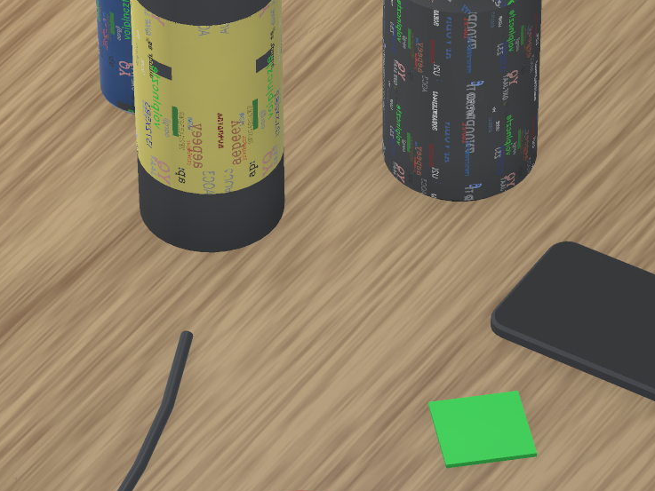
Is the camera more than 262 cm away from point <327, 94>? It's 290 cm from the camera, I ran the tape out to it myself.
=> Yep.
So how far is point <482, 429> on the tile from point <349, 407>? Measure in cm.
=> 8 cm.
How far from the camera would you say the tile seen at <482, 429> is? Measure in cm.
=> 267 cm.
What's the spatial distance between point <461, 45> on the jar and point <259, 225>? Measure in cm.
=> 17 cm.
